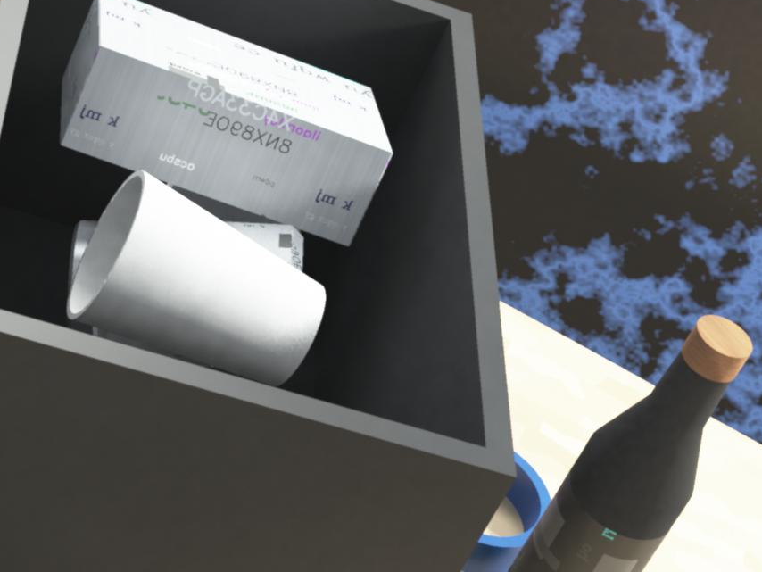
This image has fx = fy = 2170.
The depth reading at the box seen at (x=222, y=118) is 108.5 cm.
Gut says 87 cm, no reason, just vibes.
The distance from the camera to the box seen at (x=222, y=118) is 108.5 cm.
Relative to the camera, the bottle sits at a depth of 108.4 cm.
